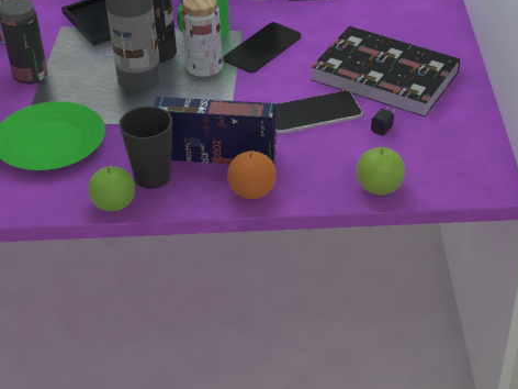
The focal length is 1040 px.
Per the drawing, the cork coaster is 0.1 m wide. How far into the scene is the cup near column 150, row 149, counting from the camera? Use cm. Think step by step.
True size ≈ 6.6 cm
Endpoints: (125, 147), (170, 147)
Apparent size = 170 - 125 = 45 px
Distance from the camera = focal length * true size / apparent size = 1040 * 6.6 / 45 = 152.5 cm
